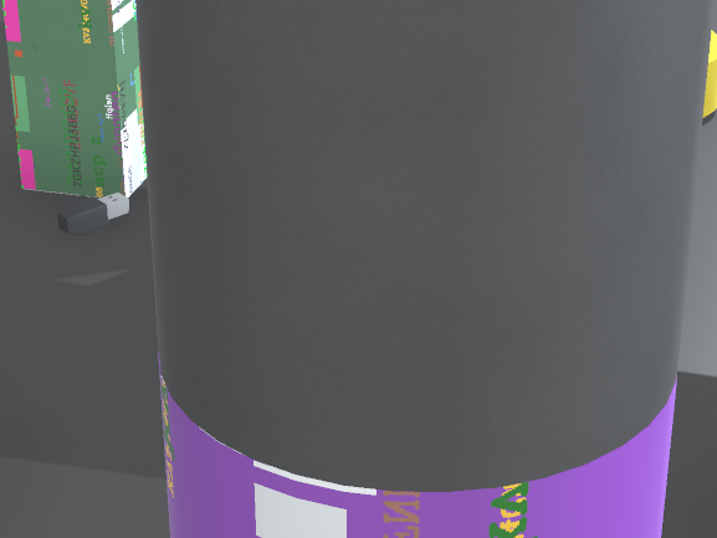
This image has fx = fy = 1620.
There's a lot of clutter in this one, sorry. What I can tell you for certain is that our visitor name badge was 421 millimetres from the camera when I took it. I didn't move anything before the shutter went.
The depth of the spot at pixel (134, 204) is 692 millimetres.
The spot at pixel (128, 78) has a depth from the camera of 681 millimetres.
